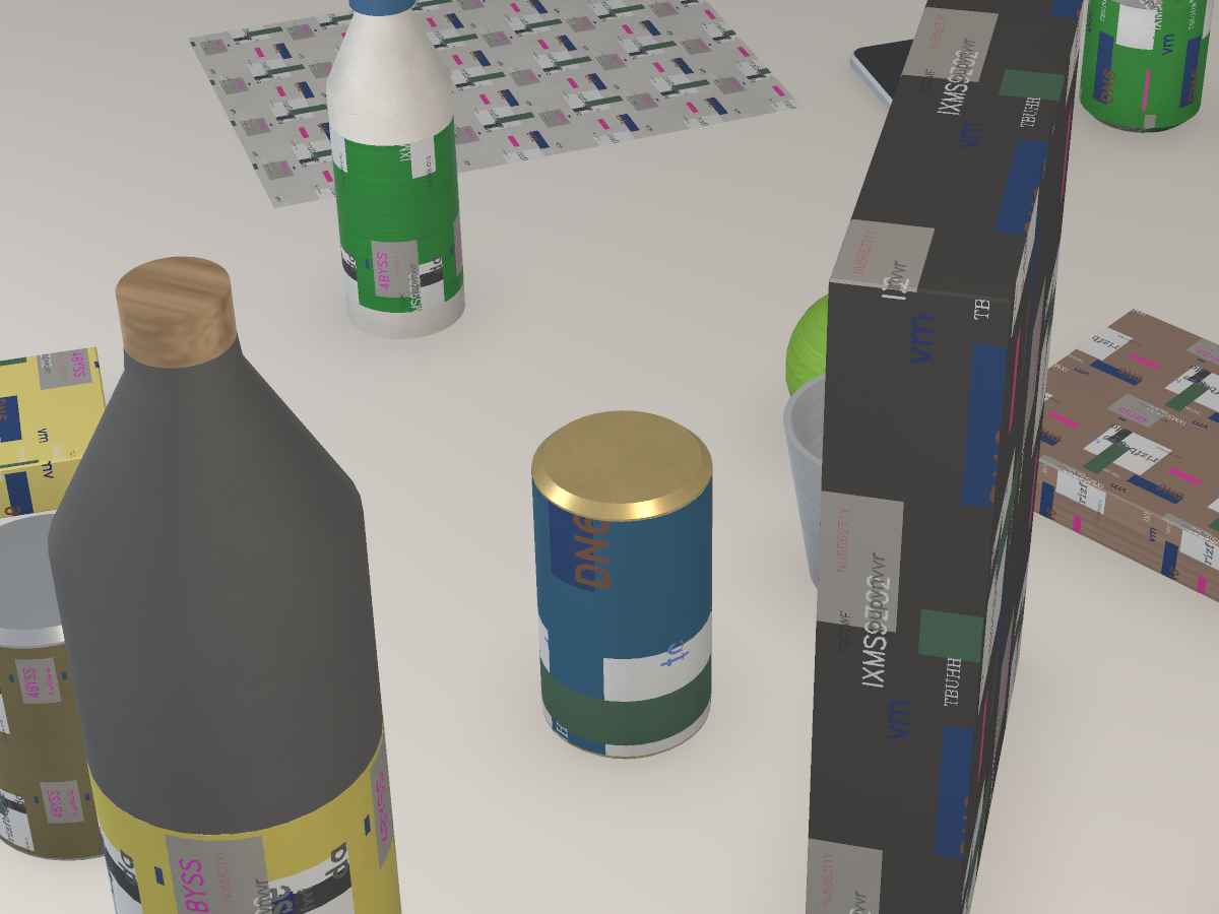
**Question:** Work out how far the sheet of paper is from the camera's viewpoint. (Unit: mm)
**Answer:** 1428

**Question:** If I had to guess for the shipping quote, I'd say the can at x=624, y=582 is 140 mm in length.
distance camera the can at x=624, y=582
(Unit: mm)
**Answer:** 918

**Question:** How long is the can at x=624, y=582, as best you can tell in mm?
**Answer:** 133

